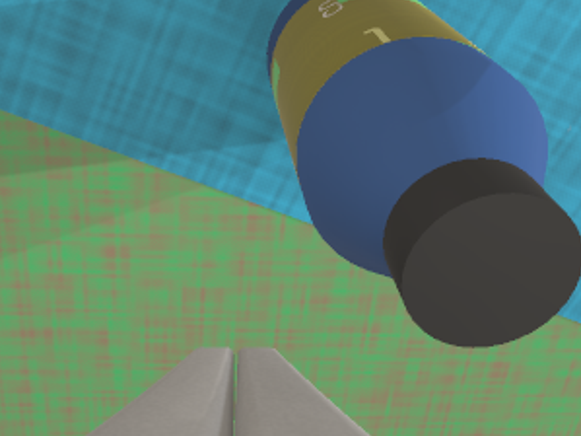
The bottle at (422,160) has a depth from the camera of 12.7 centimeters.
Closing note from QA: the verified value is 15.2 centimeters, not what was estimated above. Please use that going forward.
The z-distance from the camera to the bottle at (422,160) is 15.2 centimeters.
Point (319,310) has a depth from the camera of 32.9 centimeters.
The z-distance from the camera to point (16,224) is 29 centimeters.
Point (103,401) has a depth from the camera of 34.1 centimeters.
